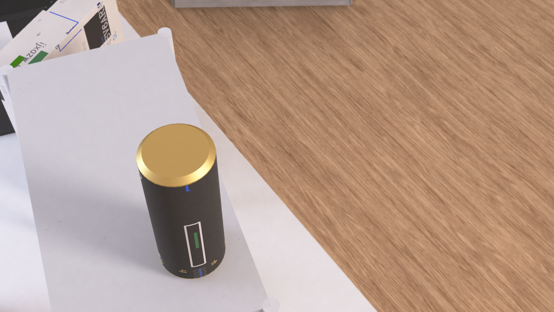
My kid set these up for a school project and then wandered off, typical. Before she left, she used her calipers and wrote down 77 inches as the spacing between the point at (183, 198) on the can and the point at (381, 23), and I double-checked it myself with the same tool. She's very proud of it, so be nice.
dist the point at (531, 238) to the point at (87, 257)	59.1 inches
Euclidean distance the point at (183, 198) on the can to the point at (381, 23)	77 inches
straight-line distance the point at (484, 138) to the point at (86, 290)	65.3 inches
